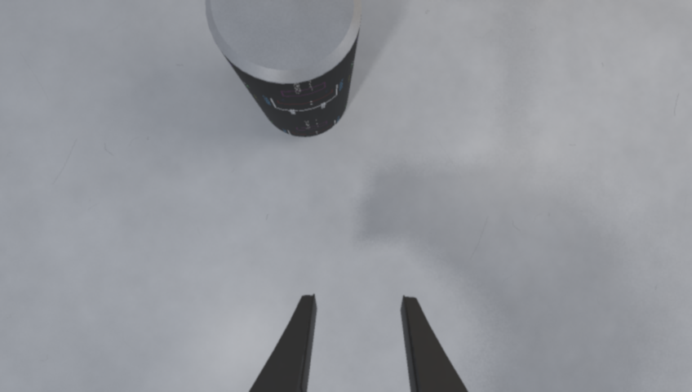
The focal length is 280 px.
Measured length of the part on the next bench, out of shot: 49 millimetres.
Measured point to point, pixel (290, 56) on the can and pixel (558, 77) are 255 millimetres apart.
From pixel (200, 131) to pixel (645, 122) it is 397 millimetres.
